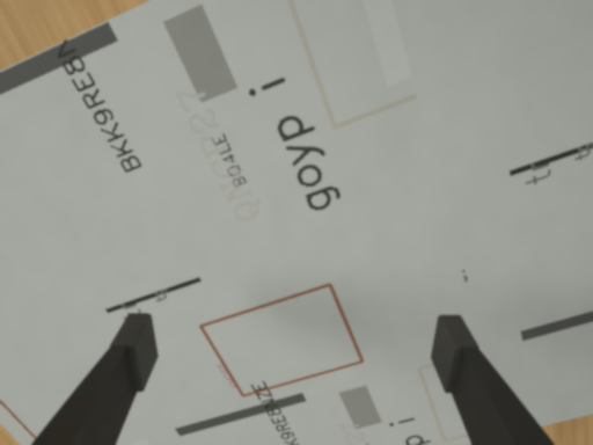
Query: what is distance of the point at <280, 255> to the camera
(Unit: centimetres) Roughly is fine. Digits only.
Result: 15
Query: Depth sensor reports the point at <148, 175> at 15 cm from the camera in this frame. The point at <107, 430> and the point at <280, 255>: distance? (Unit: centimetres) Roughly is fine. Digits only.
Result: 8
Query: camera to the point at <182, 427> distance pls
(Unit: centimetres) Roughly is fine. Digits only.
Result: 20
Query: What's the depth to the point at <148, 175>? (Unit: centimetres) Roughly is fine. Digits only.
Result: 15
